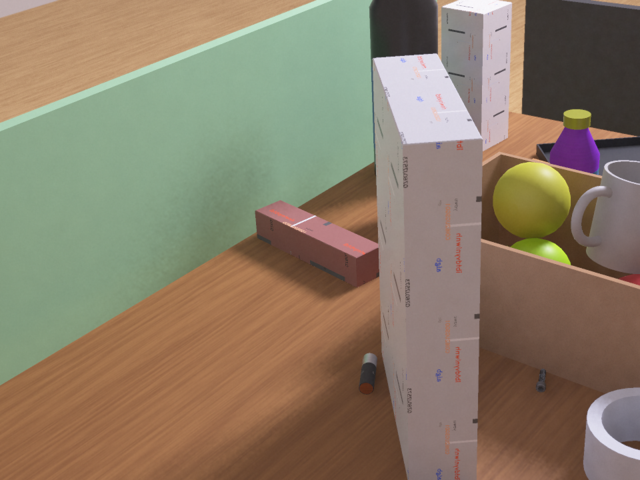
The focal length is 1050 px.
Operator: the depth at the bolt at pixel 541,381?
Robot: around 989 mm
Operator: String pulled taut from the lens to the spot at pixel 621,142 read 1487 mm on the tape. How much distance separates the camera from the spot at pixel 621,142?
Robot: 1487 mm
